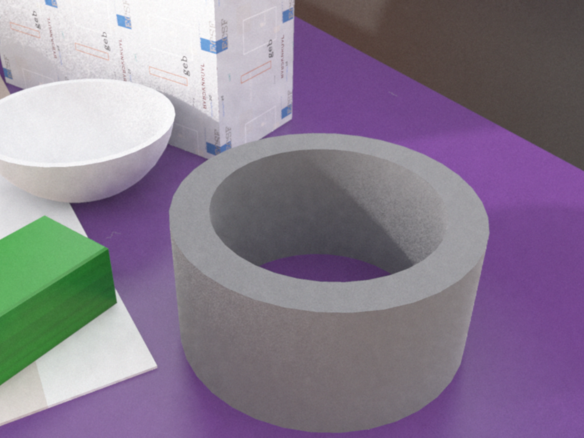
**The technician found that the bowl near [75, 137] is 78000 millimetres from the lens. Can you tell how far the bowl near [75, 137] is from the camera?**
About 341 millimetres, going by the photo. Is 78000 millimetres a typo?

